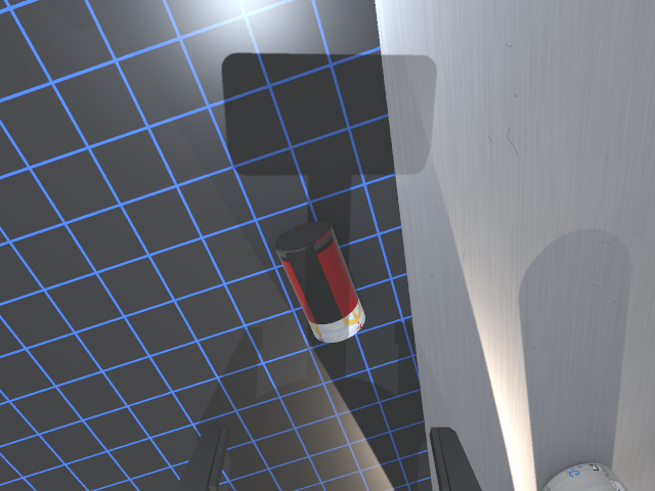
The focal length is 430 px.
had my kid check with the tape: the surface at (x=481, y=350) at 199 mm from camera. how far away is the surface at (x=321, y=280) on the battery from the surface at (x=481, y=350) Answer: 96 mm.
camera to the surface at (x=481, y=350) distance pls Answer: 199 mm.
